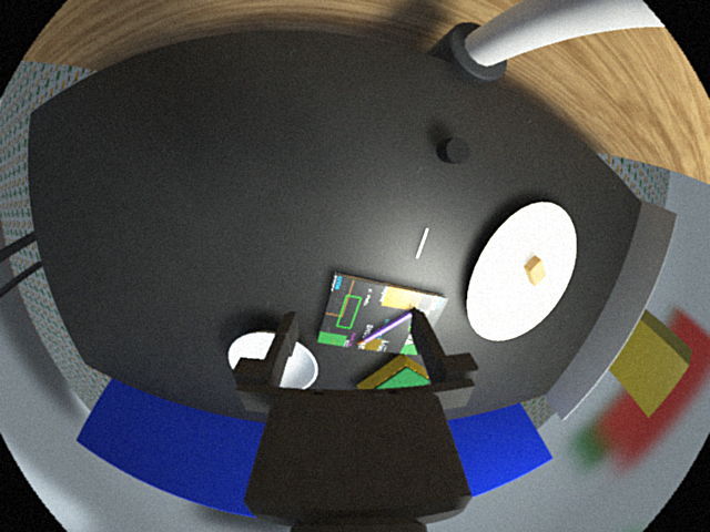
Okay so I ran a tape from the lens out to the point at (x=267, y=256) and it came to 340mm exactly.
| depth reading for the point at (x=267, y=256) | 340mm. |
